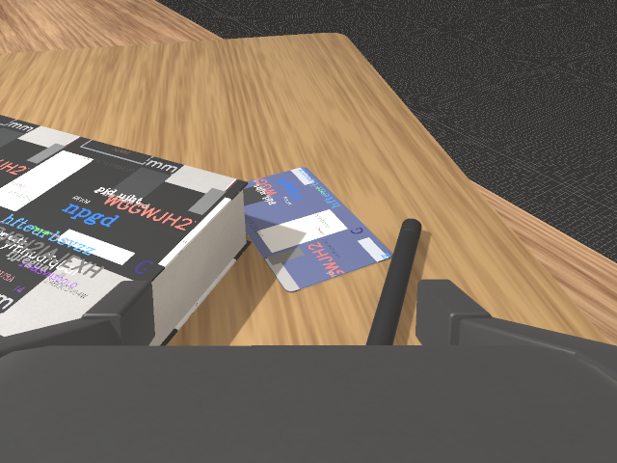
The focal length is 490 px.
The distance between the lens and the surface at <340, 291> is 21 centimetres.
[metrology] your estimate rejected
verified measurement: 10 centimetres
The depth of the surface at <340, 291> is 10 centimetres.
